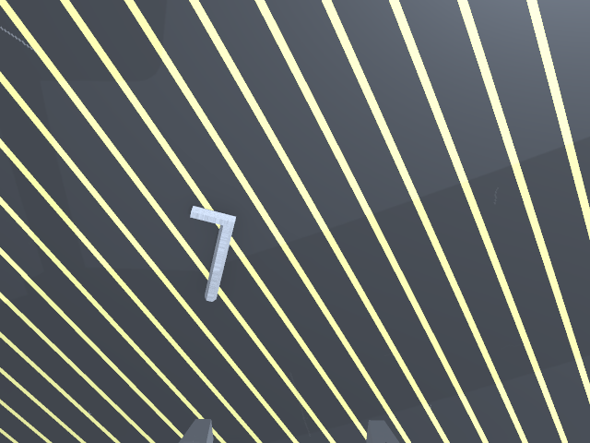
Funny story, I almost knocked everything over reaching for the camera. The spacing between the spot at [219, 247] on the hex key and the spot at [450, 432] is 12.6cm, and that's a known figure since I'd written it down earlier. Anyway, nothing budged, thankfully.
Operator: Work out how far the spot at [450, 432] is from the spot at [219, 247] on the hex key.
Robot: 12.6cm
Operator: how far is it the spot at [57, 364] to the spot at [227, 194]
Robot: 10.6cm
